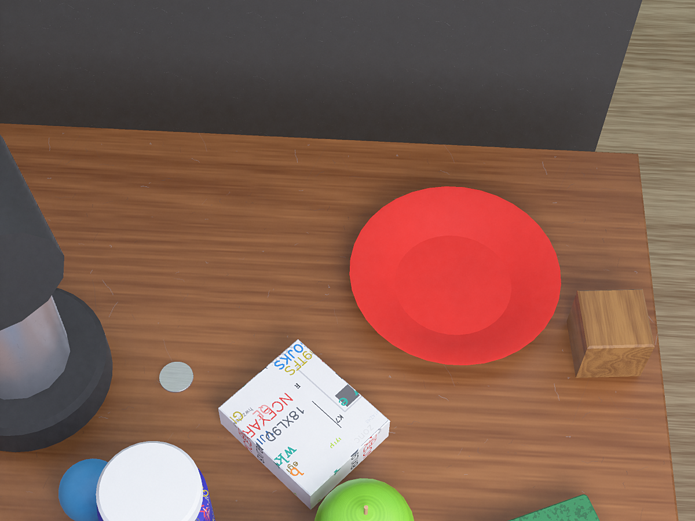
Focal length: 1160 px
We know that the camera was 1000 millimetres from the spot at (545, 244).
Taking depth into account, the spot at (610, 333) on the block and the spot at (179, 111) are 623 millimetres apart.
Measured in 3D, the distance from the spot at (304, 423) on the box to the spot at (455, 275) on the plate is 201 millimetres.
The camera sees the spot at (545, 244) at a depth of 1000 millimetres.
